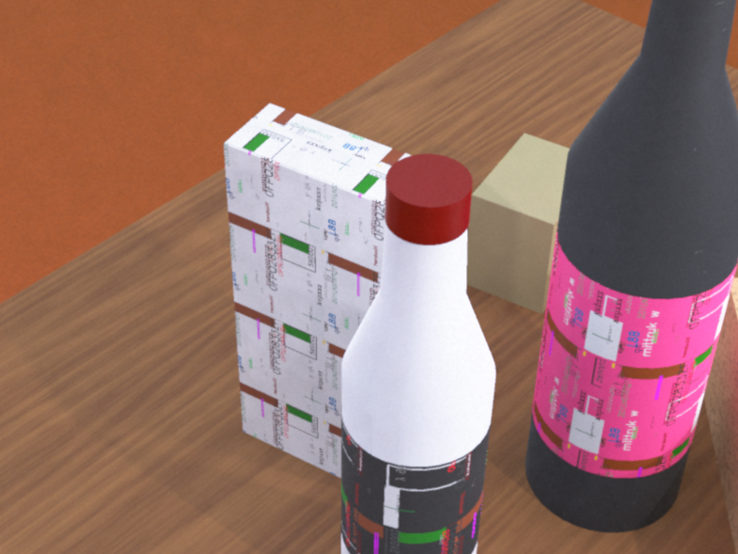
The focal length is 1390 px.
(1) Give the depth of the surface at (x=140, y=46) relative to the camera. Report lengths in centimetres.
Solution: ~259.4 centimetres
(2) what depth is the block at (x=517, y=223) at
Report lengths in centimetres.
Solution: ~73.6 centimetres
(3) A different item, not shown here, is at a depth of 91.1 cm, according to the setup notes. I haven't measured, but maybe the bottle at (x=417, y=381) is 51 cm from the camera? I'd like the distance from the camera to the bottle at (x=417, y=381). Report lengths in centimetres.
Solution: ~51.1 centimetres
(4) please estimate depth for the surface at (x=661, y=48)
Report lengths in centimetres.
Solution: ~50.9 centimetres
